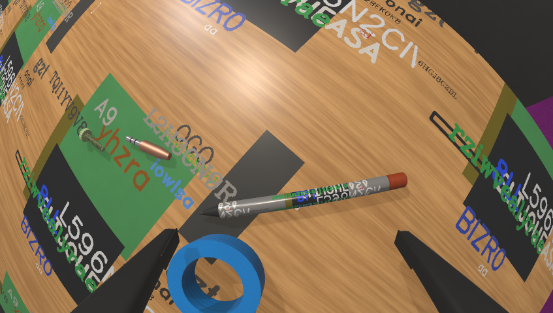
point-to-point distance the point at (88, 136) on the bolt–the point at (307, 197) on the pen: 14.7 centimetres
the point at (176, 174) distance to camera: 13.8 centimetres
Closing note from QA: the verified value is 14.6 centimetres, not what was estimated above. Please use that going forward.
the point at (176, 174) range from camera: 14.6 centimetres
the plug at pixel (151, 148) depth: 14.2 centimetres
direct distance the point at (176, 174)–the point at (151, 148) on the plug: 2.2 centimetres
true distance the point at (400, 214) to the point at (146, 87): 18.2 centimetres
